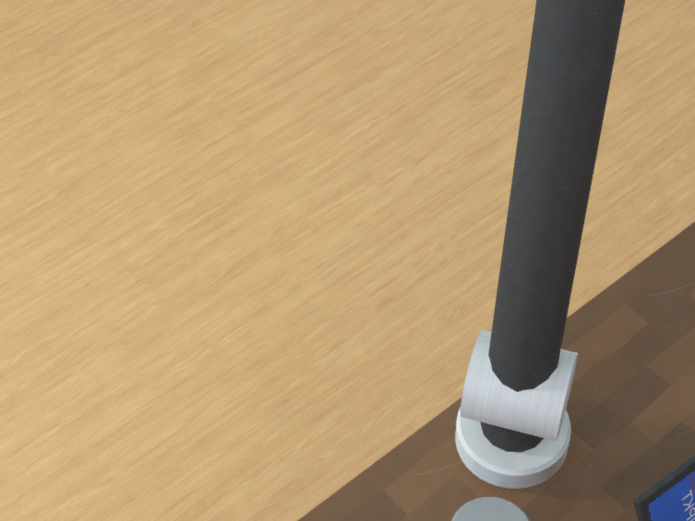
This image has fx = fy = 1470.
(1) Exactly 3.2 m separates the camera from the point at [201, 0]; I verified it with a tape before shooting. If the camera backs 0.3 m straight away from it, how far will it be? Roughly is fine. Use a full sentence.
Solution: It works out to 3.5 m.
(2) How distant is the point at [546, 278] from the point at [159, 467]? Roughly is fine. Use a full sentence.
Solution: A string stretched from the point at [159, 467] to the point at [546, 278] would measure 1.2 m.
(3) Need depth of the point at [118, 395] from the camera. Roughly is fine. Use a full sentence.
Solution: The camera is separated from the point at [118, 395] by 2.6 m.
